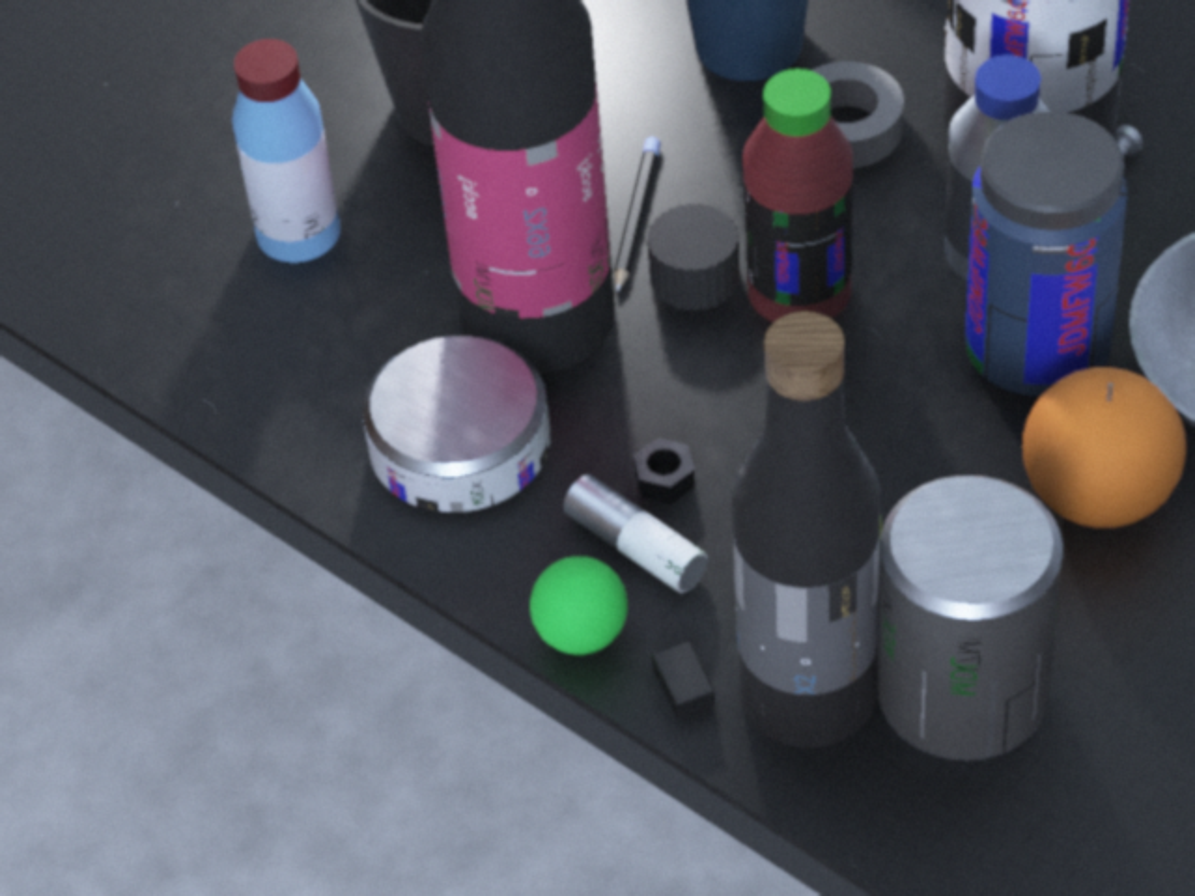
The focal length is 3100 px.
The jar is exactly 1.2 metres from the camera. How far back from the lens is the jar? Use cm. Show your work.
Depth = 120.0 cm (as stated)
No estimate is needed, so the answer is 120.0 cm.
